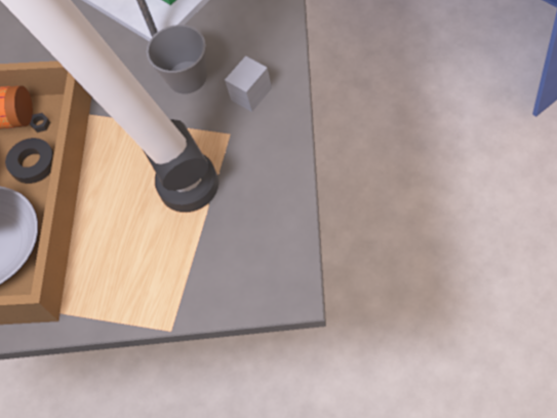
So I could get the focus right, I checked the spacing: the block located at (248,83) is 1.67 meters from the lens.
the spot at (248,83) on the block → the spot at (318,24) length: 1.6 meters
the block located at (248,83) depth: 1.67 meters
